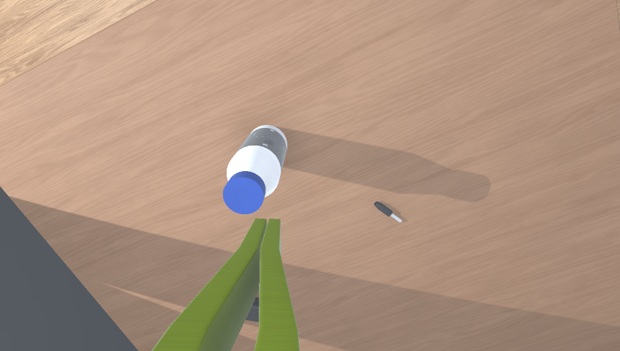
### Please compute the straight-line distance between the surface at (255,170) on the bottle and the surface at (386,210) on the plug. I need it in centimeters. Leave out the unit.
20

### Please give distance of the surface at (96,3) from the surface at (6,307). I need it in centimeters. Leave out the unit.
81.2

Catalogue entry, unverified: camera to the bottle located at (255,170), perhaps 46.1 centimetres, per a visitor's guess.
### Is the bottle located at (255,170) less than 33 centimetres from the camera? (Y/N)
Y

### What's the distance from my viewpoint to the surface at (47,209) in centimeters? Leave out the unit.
40.7

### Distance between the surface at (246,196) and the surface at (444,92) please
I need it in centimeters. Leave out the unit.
24.7

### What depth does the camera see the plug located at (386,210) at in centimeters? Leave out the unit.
39.7

